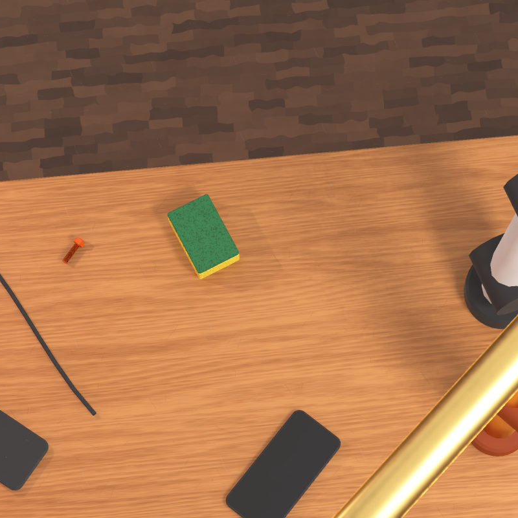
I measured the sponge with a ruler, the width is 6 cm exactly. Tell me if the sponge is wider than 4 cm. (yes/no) yes
